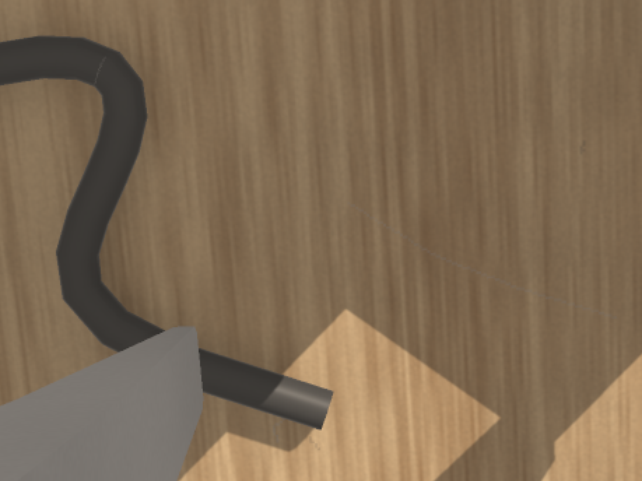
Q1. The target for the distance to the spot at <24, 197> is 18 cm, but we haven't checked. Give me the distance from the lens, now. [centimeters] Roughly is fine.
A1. 16 cm

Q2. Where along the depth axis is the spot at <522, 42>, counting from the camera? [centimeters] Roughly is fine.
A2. 15 cm

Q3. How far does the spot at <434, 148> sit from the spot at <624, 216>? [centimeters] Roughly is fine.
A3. 3 cm

